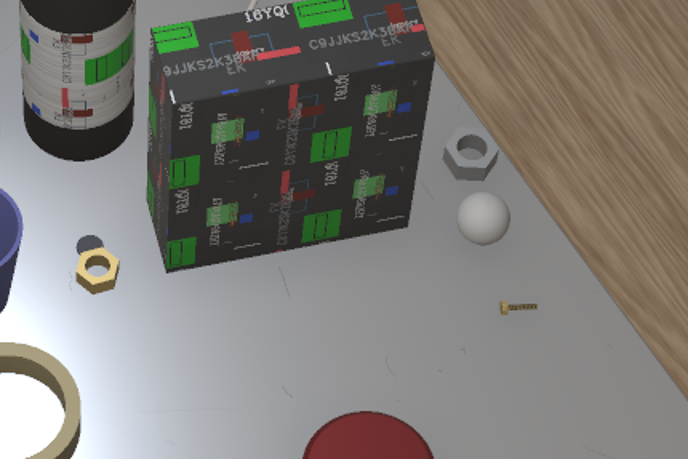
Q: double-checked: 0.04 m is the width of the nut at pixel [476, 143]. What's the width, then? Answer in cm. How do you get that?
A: Actual span = 4.0 cm (from the question)
No estimate is needed, so the answer is 4.0 cm.
